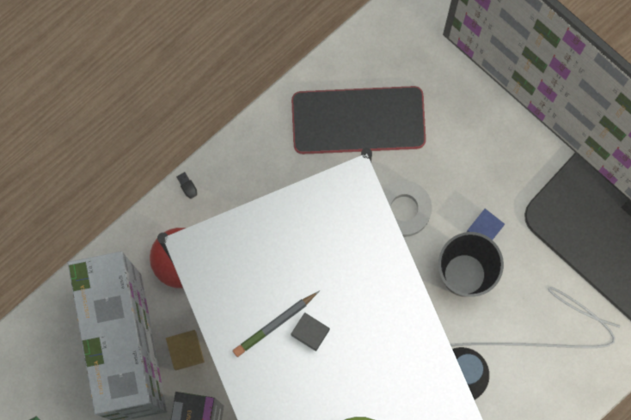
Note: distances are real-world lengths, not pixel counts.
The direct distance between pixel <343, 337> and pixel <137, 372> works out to 39 cm.
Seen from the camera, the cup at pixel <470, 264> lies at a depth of 212 cm.
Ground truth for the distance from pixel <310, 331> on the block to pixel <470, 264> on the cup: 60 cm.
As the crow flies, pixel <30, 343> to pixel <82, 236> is 84 cm.
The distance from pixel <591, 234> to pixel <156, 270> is 50 cm.
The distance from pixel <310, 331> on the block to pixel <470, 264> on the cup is 60 cm.
